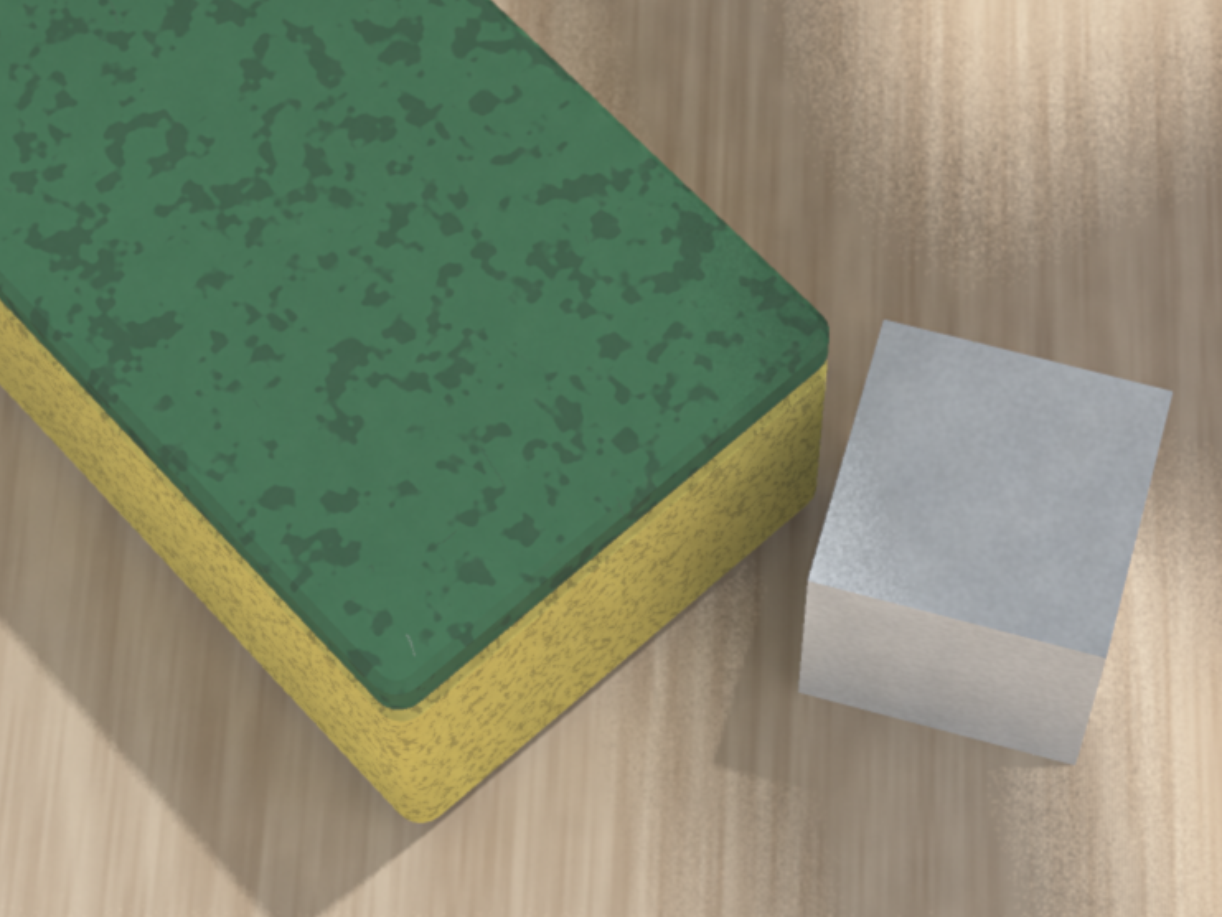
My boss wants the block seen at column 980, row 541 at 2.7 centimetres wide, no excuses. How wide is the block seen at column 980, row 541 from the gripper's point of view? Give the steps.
Distance ≈ 35.2 cm
Edge pixels: (830, 505), (1124, 578)
Size in pixels = √((1124 − 830)² + (578 − 505)²) = 303 px
Focal length ≈ 3620 px
Actual size = distance × size in pixels / focal length = 35.2 × 303 / 3620 = 2.9 cm
